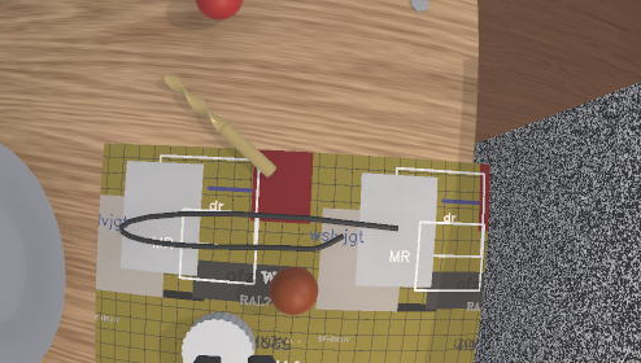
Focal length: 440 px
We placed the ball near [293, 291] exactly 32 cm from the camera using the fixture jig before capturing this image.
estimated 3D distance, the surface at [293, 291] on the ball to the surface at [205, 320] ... 8 cm
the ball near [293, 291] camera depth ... 32 cm
